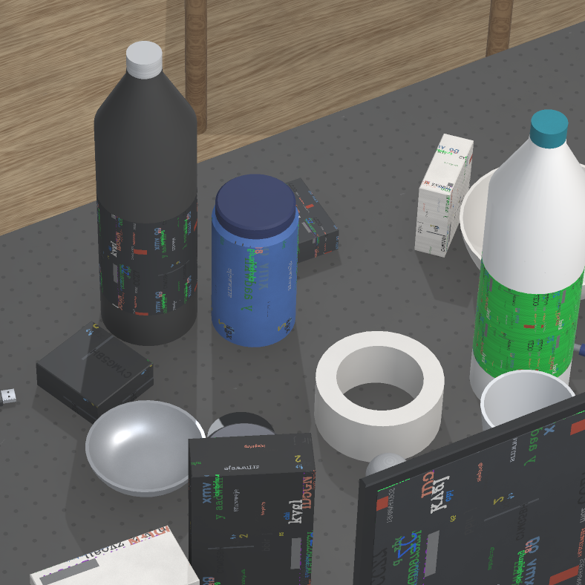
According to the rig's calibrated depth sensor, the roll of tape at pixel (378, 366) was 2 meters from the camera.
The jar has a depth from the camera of 1.97 meters.
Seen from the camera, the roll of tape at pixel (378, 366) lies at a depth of 2 meters.
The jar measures 0.06 meters across.
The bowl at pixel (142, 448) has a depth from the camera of 1.96 meters.
